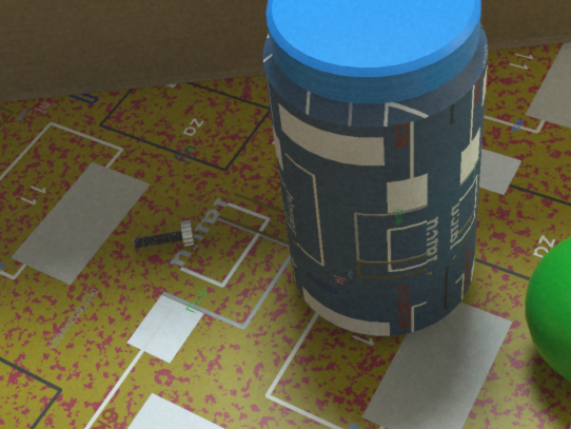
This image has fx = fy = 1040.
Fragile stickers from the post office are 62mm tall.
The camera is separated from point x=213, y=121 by 494mm.
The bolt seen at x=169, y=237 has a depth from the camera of 441mm.
